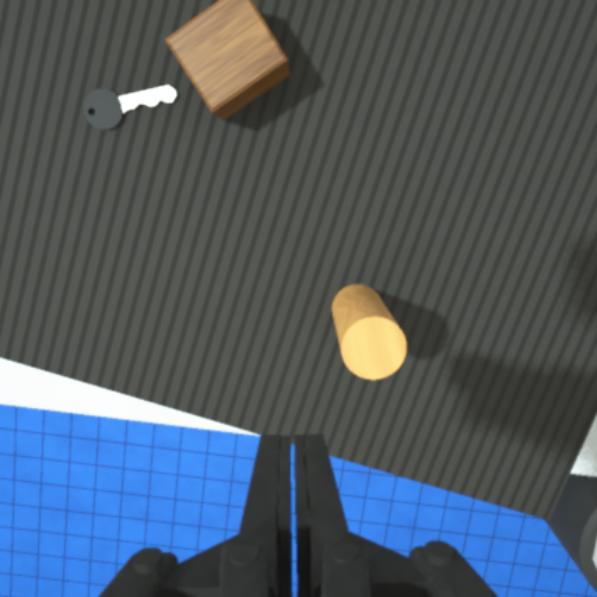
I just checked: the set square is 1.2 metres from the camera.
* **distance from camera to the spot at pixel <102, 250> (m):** 0.321
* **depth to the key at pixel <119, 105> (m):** 0.301
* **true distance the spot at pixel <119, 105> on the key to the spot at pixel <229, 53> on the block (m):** 0.077
